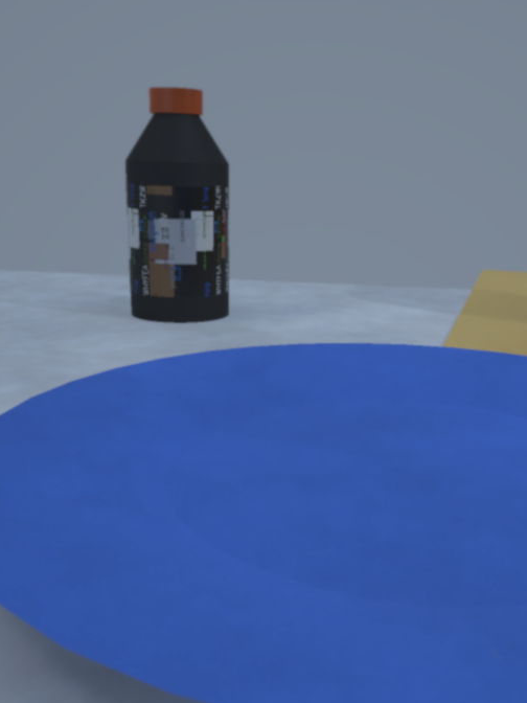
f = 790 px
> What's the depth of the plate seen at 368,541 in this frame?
0.185 meters.
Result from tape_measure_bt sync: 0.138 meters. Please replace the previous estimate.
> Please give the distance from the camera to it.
0.138 meters.
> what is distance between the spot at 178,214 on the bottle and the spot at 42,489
0.204 meters.
